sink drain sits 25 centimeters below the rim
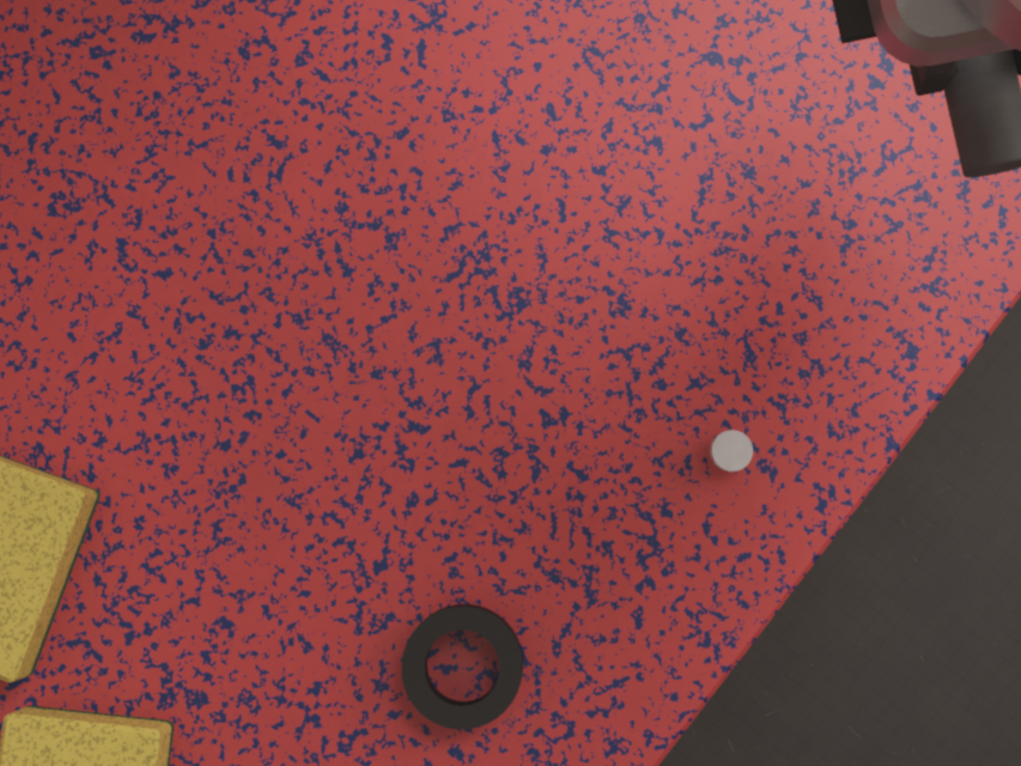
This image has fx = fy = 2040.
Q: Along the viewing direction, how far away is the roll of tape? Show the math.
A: Physical size ~ 5.2 cm
Edges: (401, 667), (522, 667)
Apparent size = 522 - 401 = 121 px
Distance = focal length * physical size / apparent size = 2040 * 5.2 / 121 = 87.7 cm
